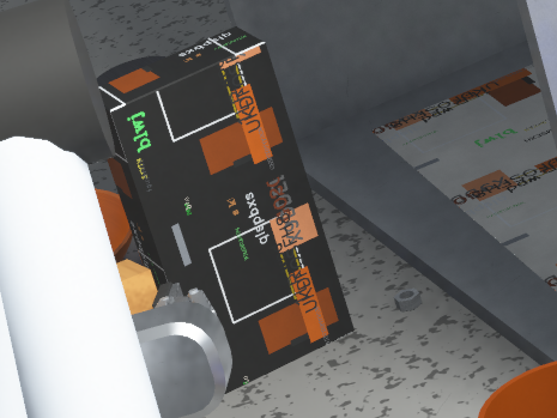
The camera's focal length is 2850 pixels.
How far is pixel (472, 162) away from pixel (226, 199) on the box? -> 0.228 meters
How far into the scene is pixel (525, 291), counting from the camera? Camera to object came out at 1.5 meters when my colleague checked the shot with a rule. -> 1.5 meters
